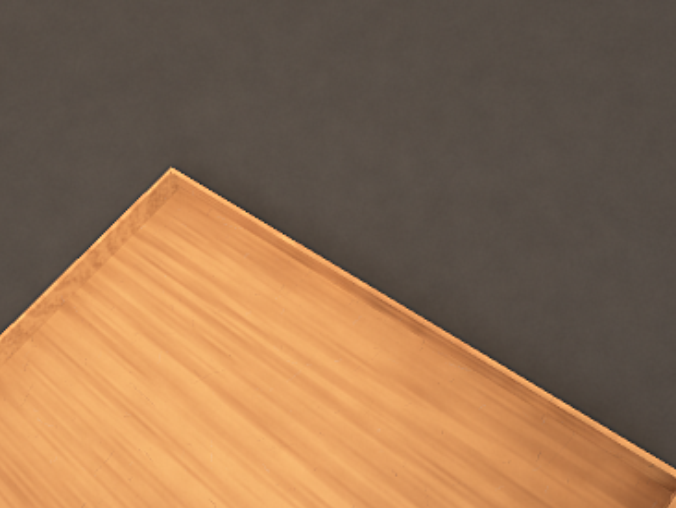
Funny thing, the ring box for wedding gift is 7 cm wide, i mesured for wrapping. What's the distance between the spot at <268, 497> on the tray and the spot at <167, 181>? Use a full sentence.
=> Measured point to point, the spot at <268, 497> on the tray and the spot at <167, 181> are 18.2 cm apart.
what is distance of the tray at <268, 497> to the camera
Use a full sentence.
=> Along the camera's viewing axis, the tray at <268, 497> is 28.3 cm out.
